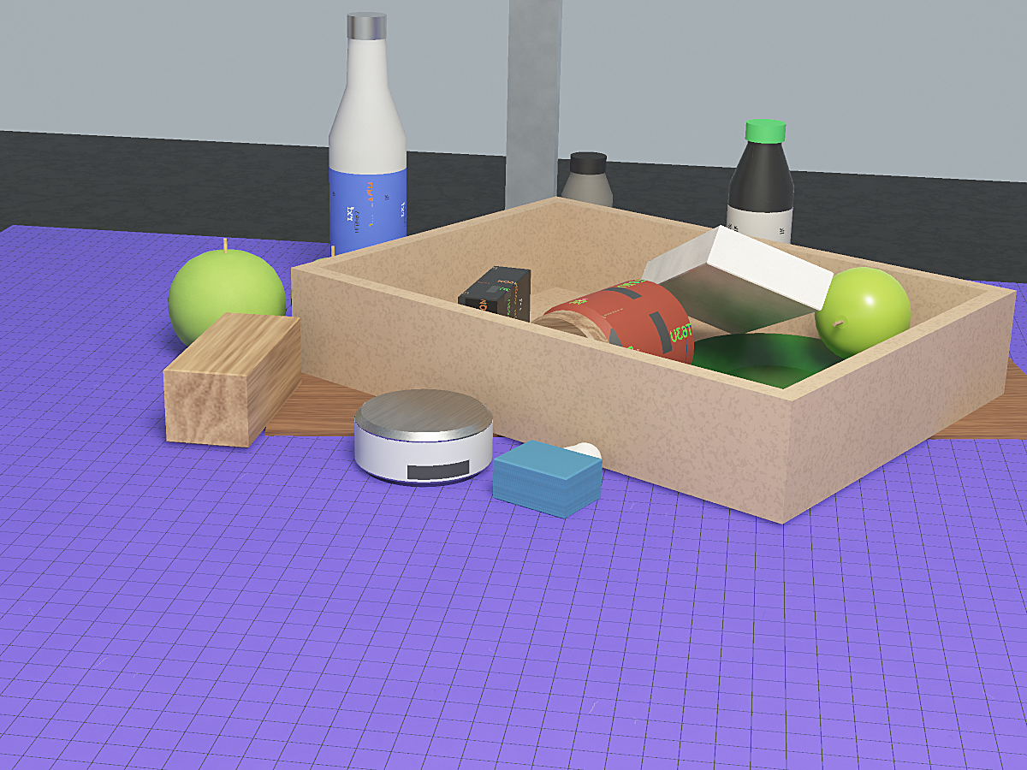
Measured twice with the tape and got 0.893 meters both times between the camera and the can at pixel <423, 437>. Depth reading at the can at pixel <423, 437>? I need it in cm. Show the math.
Distance ≈ 89.3 cm (your figure)
So the depth is 89.3 cm.
